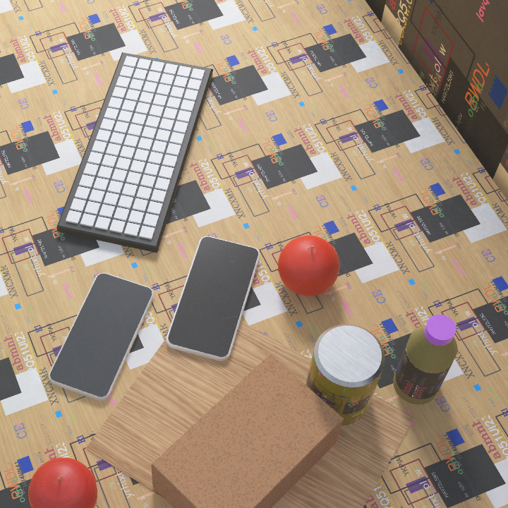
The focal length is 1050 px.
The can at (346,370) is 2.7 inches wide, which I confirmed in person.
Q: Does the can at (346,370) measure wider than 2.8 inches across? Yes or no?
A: No
